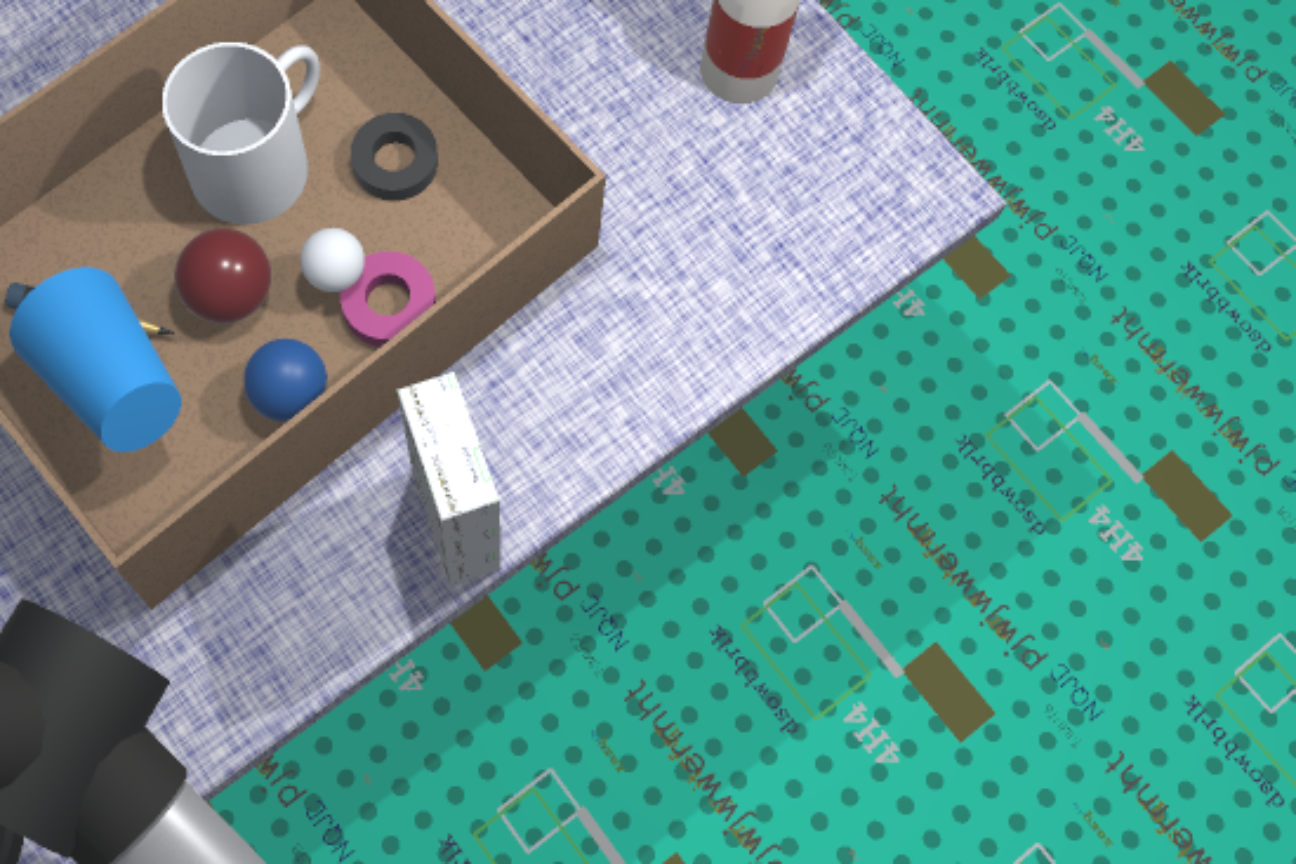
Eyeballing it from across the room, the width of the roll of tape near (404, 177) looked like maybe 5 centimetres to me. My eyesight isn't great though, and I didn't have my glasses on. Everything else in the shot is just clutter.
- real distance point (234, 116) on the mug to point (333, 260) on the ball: 17 centimetres.
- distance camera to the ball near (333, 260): 123 centimetres.
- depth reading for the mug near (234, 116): 133 centimetres.
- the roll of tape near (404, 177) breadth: 6 centimetres.
